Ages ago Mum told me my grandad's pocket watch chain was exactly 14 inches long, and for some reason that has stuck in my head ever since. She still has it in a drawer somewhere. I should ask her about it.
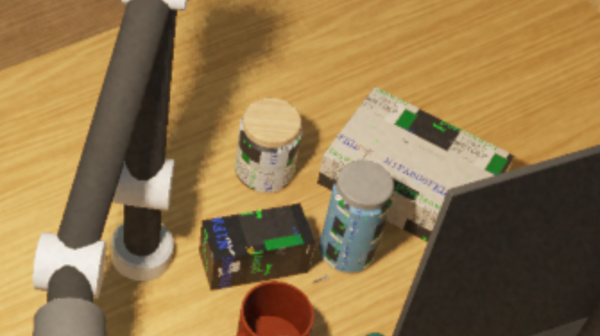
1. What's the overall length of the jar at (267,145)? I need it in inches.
roughly 4.9 inches
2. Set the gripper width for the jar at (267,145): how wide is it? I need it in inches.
roughly 3 inches
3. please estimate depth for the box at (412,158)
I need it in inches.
roughly 58.7 inches
